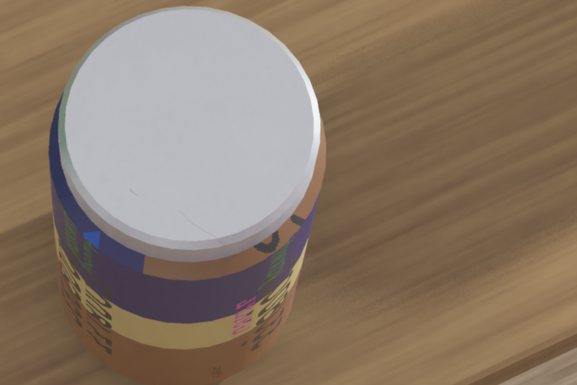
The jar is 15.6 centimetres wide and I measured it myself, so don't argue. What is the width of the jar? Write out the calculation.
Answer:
Real size ~ 15.6 cm (as stated)
No estimate is needed, so the answer is 15.6 cm.
